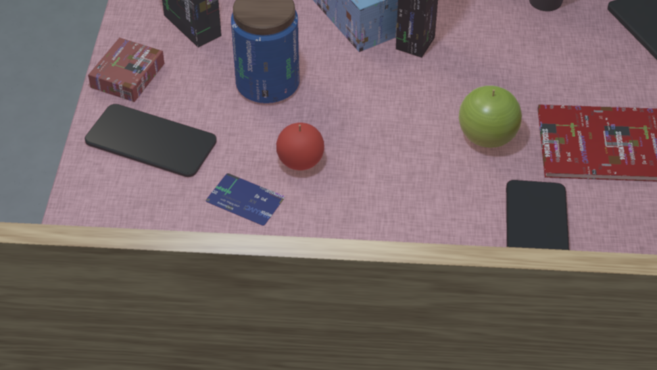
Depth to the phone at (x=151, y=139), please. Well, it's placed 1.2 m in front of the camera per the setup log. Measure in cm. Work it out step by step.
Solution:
Depth = 120.0 cm (your figure)
Answer: 120.0 cm
